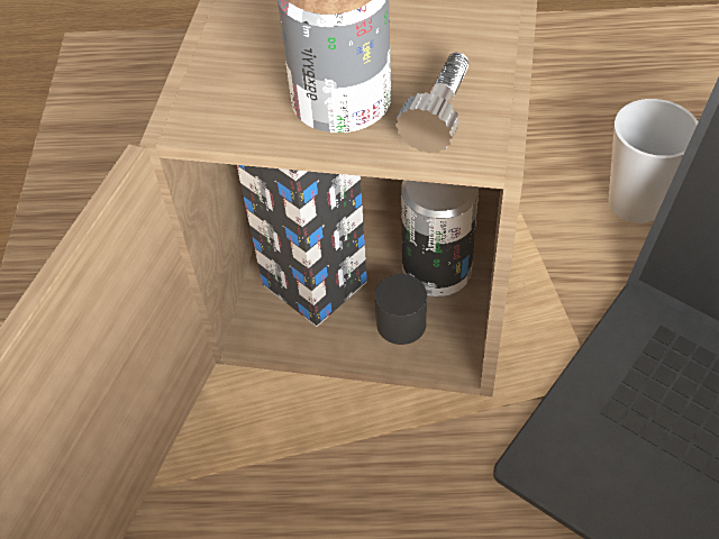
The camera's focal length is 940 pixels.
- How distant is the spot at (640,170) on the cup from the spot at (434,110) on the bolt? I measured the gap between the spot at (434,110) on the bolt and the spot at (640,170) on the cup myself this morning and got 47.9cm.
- 47.9cm
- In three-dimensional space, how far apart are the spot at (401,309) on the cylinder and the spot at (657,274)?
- Approx. 32.9cm
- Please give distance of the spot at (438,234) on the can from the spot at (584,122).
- Approx. 43cm
